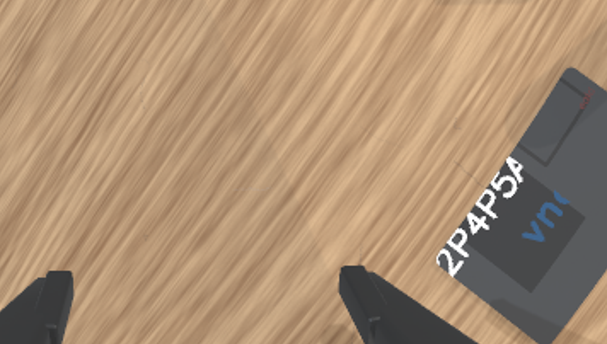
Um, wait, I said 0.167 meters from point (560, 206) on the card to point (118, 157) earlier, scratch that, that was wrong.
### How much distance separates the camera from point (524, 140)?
0.241 meters

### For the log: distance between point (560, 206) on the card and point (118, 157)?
0.174 meters

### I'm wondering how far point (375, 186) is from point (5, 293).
0.17 meters

